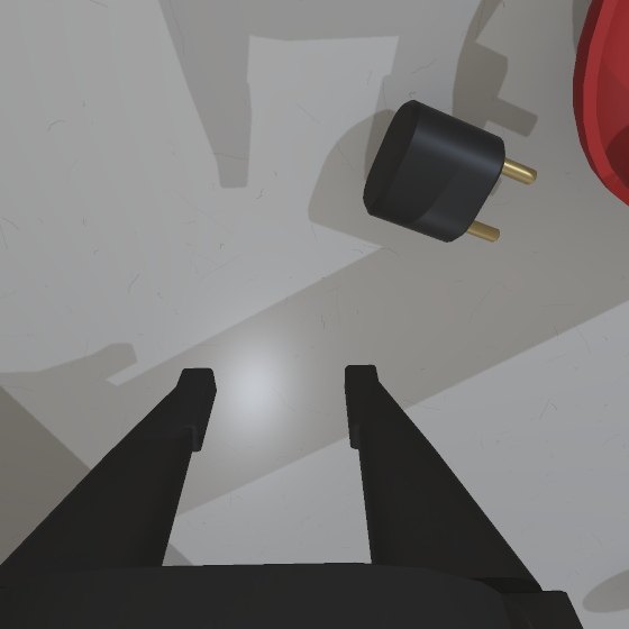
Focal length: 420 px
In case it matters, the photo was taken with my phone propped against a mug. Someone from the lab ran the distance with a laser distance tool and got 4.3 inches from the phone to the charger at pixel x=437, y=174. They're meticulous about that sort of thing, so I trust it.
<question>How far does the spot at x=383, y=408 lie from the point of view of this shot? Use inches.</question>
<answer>3.9 inches.</answer>
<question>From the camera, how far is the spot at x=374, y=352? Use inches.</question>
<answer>6.7 inches.</answer>
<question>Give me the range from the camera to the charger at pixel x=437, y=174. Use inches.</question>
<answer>4.3 inches.</answer>
